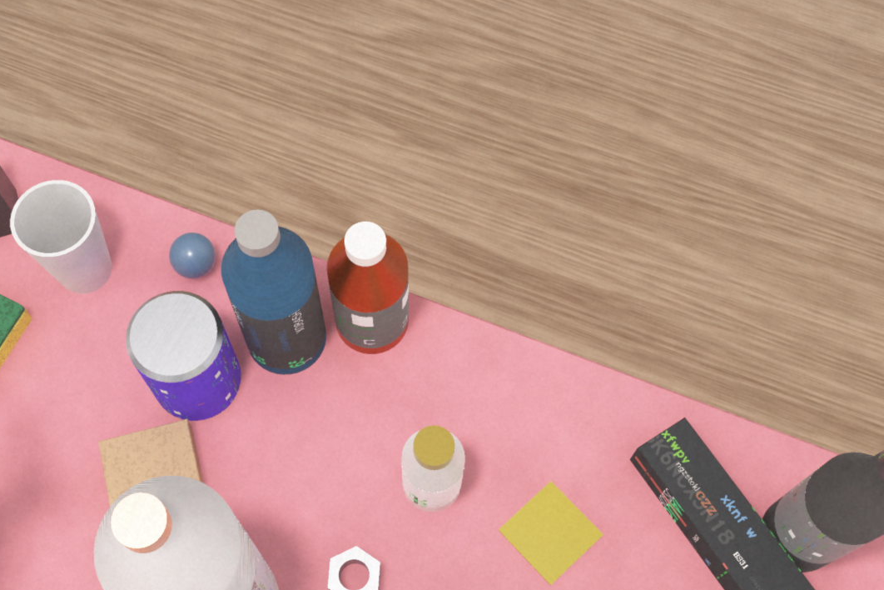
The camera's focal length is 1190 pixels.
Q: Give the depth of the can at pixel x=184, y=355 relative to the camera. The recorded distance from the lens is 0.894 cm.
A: It looks closer to 0.894 meters, so I'd double-check that 0.894 cm.
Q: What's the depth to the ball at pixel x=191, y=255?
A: around 1.003 meters
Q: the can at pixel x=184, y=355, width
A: around 0.07 meters
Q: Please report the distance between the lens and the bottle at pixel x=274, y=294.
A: around 0.857 meters
